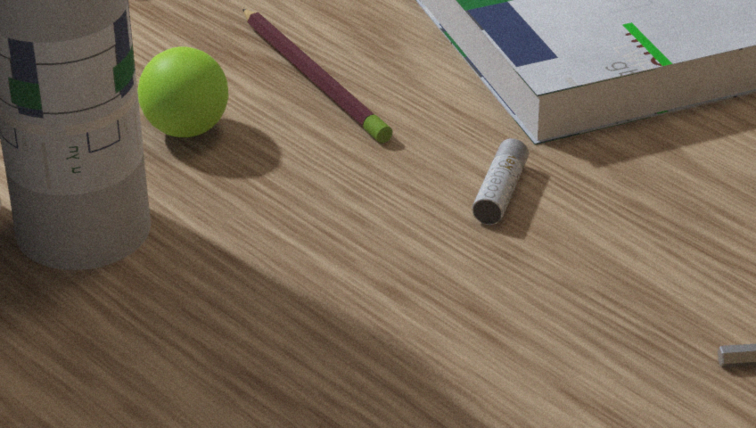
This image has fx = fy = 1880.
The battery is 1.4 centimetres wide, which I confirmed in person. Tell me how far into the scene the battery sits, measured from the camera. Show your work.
Physical size = 1.4 cm (from the question)
Endpoints: (487, 175), (514, 188)
Size in pixels = sqrt((514 - 487)**2 + (188 - 175)**2) = 30 px
Depth = focal length * physical size / size in pixels = 1880 * 1.4 / 30 = 87.7 cm
